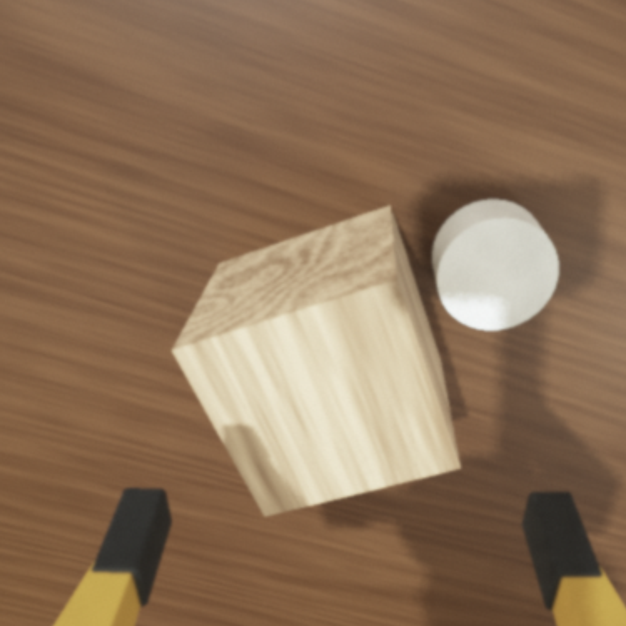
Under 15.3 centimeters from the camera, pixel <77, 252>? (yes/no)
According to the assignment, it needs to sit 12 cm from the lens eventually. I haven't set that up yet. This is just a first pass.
no

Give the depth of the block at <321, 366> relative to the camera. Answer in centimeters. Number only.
16.6

